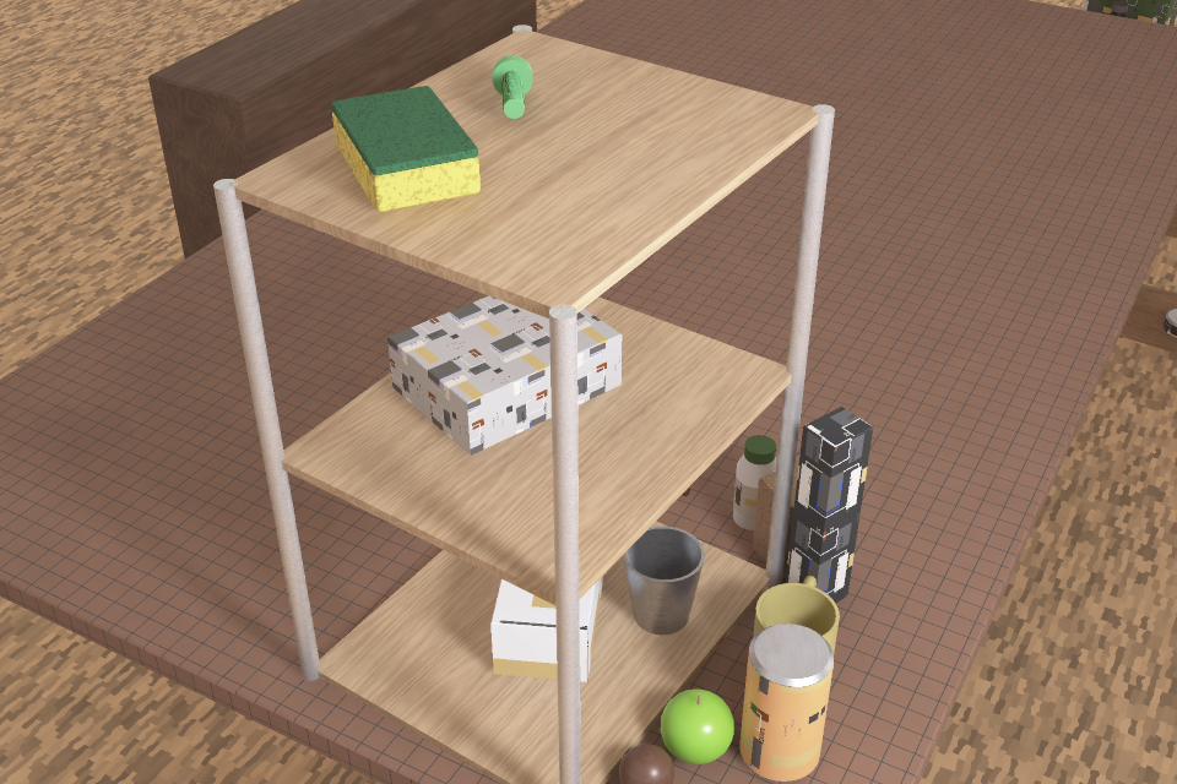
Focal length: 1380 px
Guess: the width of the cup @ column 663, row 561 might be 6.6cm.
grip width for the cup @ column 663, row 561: 6.4cm
